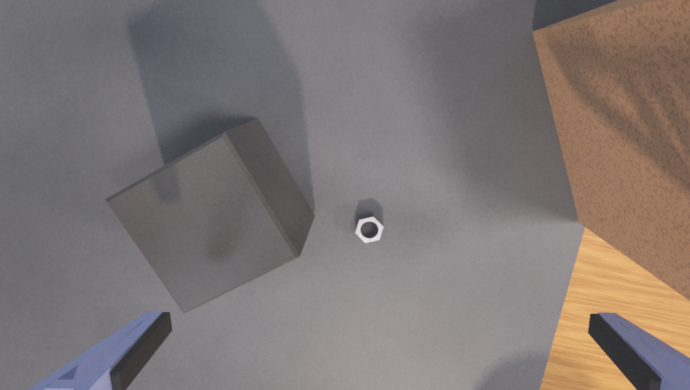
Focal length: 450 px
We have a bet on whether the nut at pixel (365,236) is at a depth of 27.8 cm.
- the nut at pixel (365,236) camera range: 17.4 cm.
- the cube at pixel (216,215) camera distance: 13.2 cm.
